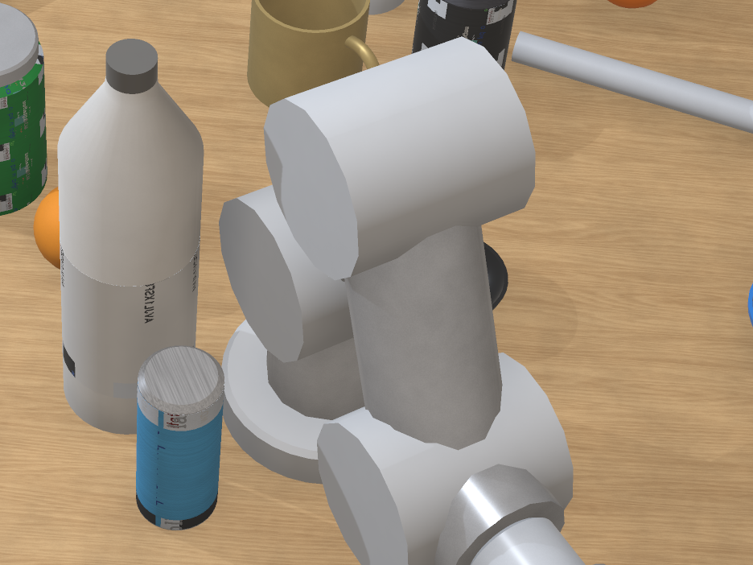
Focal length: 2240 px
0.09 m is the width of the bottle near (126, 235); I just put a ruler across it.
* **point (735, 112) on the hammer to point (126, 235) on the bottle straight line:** 0.61 m.
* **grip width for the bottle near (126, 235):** 0.09 m.
